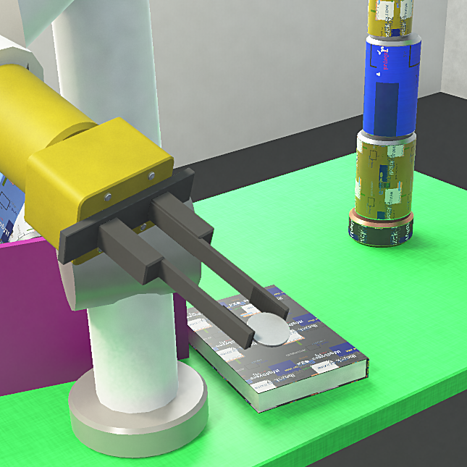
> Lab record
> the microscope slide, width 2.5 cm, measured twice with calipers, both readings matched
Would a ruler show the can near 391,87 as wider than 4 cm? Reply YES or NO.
YES
